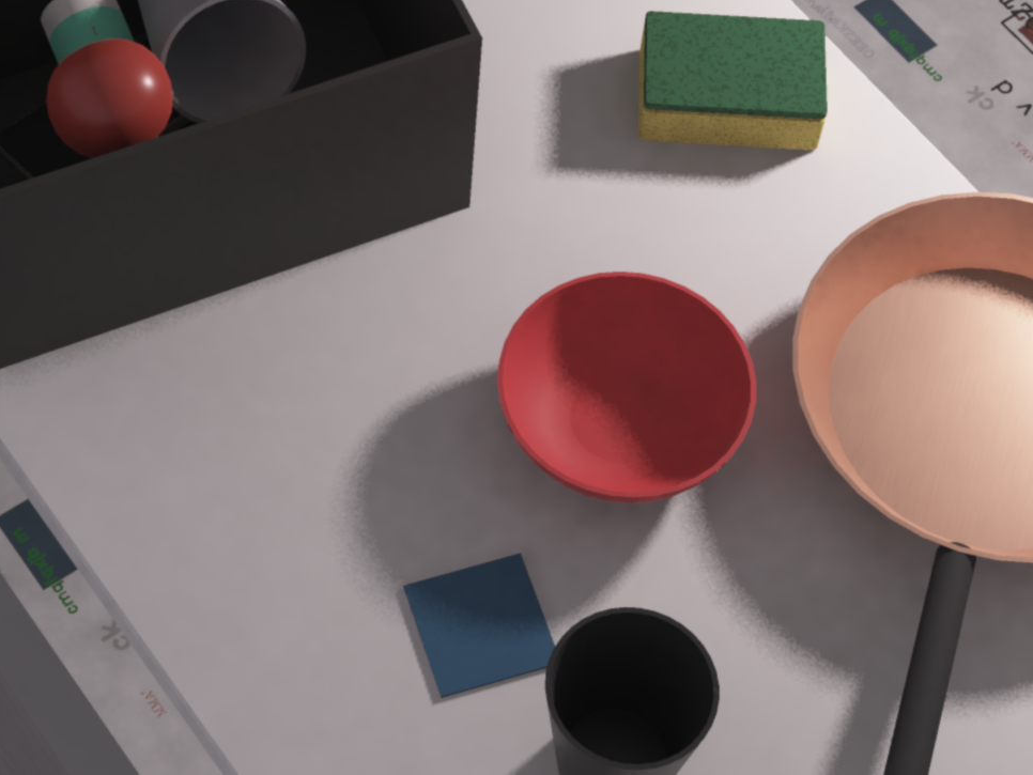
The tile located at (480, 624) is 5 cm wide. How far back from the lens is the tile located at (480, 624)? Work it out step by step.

Actual size ≈ 5.0 cm, as given
Edges: (423, 641), (540, 608)
Apparent size = √((540 − 423)² + (641 − 608)²) = 122 px
Focal length ≈ 2560 px
Distance = focal length × actual size / apparent size = 2560 × 5.0 / 122 = 104.9 cm
